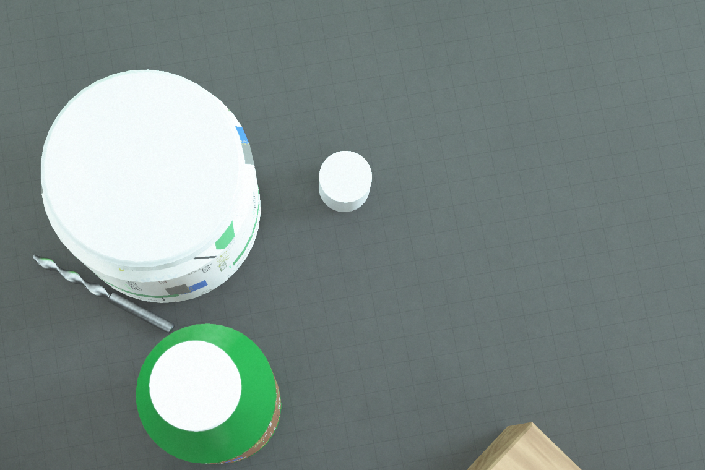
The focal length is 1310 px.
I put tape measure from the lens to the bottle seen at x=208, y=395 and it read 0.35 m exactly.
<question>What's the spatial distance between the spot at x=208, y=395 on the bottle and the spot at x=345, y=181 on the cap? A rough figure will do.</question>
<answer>0.14 m</answer>
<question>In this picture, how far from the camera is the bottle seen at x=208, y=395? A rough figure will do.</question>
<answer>You said it's 0.35 m.</answer>
